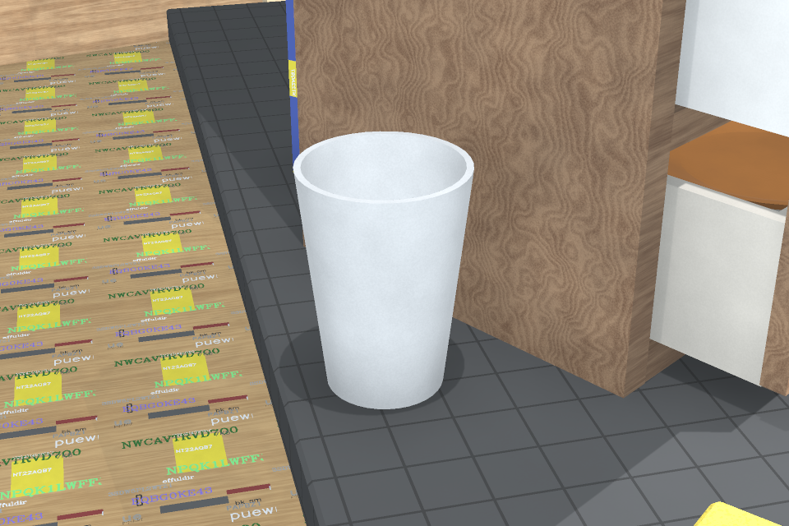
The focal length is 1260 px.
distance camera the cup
49.2 cm

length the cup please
11.7 cm

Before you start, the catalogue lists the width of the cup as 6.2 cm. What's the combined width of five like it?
31 cm

